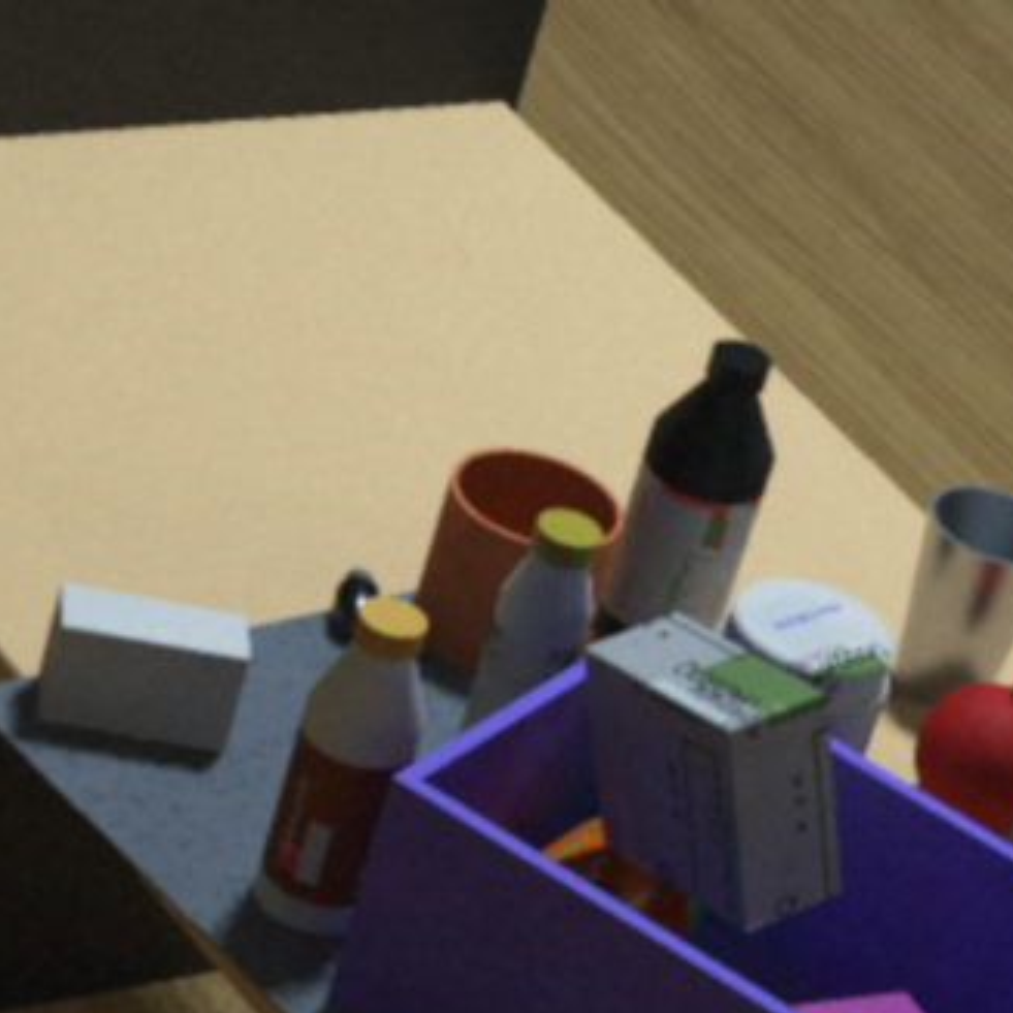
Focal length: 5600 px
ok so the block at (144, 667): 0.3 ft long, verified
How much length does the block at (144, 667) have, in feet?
0.3 ft
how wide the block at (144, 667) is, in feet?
About 0.2 ft
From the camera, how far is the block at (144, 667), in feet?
About 8.6 ft
